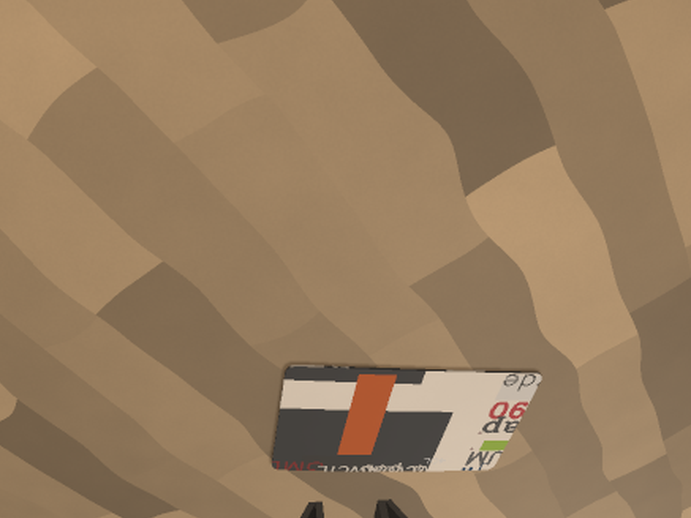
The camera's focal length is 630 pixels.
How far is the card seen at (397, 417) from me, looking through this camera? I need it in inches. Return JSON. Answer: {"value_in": 8.1}
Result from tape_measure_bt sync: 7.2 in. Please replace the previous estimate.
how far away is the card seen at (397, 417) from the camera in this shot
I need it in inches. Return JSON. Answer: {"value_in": 7.2}
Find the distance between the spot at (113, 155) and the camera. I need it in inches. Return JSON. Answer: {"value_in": 4.9}
